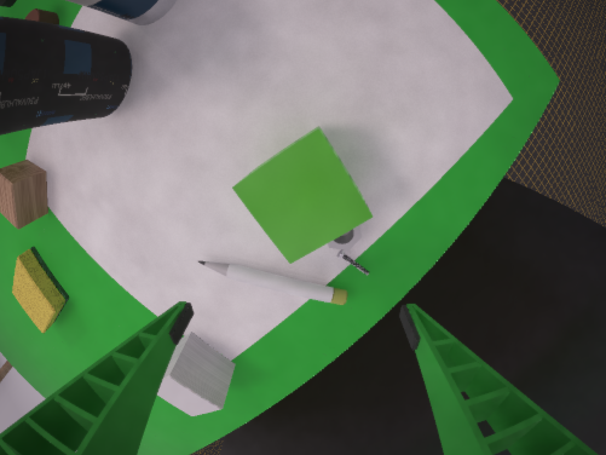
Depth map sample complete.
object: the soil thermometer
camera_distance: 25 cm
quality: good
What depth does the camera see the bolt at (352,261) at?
15 cm.

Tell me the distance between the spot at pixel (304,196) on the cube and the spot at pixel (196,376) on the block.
17 cm.

